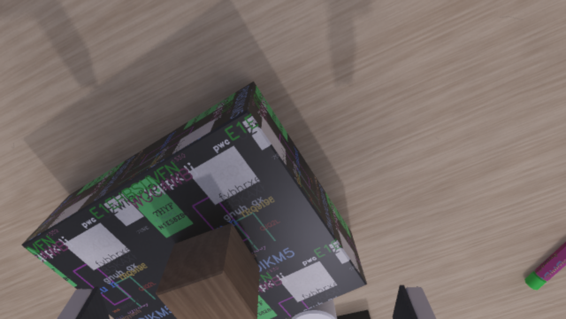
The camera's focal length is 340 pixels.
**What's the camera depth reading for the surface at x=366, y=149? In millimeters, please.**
176 millimeters

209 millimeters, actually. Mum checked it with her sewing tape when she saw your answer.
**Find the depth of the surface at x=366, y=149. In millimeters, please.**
209 millimeters

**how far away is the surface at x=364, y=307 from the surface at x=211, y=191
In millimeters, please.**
181 millimeters

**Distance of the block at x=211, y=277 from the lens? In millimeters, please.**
145 millimeters

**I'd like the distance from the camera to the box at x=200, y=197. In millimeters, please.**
165 millimeters

